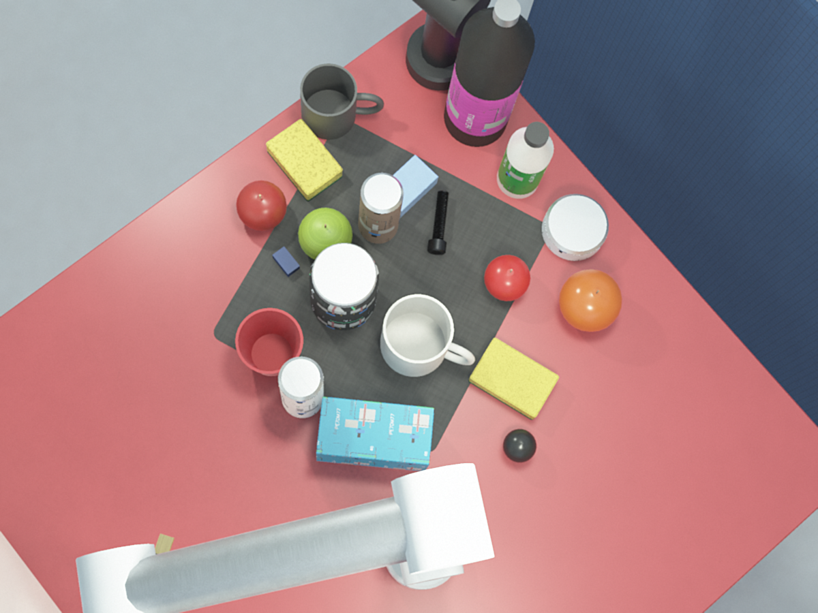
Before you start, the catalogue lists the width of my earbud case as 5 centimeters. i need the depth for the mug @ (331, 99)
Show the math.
Real size: about 8.6 cm
Opposite edges: (302, 119), (356, 82)
Size in pixels = sqrt((356 - 302)^2 + (119 - 82)^2) = 65 px
Focal length: about 1260 px
Depth = focal length * real size / size in pixels = 1260 * 8.6 / 65 = 166.7 cm
